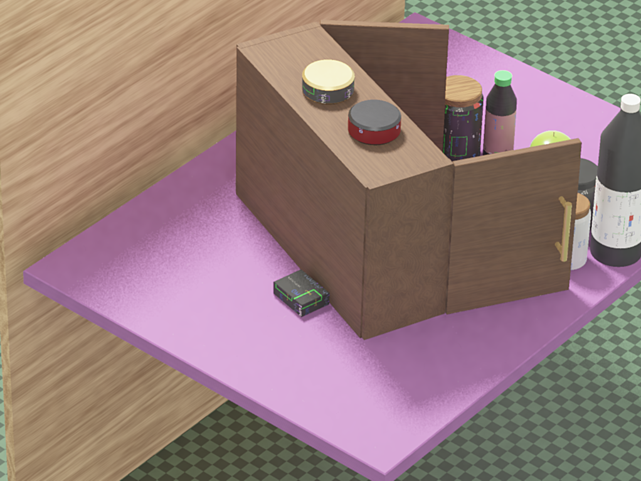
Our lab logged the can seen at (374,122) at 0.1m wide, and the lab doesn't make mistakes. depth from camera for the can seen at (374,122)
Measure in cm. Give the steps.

Physical size ≈ 10.0 cm (your figure)
Edge pixels: (348, 122), (401, 122)
Size in pixels = 401 - 348 = 53 px
Focal length ≈ 3130 px
Distance from the camera = focal length * physical size / size in pixels = 3130 * 10.0 / 53 = 590.6 cm
